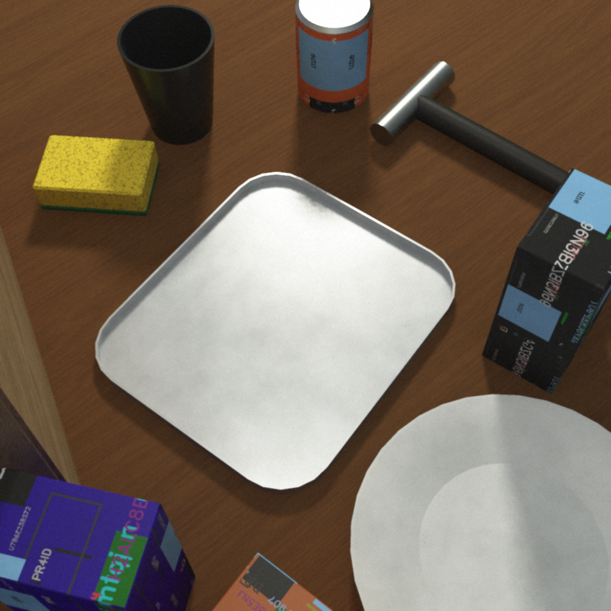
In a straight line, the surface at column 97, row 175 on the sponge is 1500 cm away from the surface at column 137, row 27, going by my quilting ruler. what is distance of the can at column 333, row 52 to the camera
81.4 cm
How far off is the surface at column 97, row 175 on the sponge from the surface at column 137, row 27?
I think there's been a mix-up: it looks like 14.6 cm, not 1500 cm.
